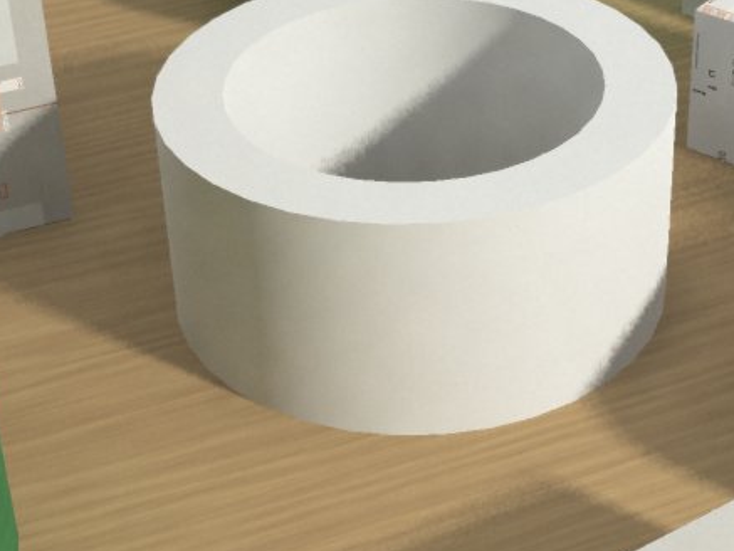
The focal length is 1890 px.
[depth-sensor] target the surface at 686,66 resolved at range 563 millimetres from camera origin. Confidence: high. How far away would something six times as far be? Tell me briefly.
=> It works out to 3378 millimetres.
